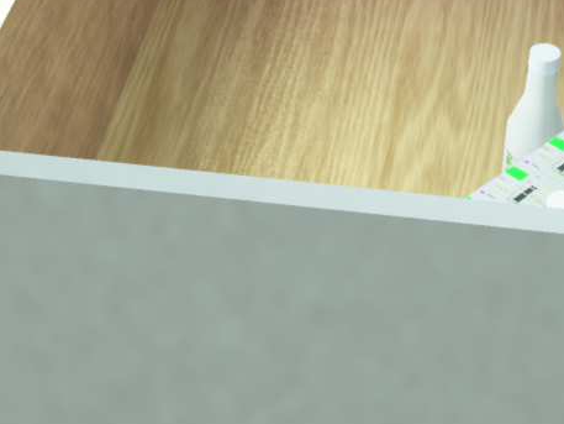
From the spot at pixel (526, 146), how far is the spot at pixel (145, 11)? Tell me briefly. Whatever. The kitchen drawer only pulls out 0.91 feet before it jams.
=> Somewhere around 1.9 feet.
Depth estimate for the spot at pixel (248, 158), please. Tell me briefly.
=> Somewhere near 5.9 feet.
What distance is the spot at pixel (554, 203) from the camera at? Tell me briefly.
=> About 4.5 feet from the camera.
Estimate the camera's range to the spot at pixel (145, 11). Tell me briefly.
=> Looks like 6.4 feet.
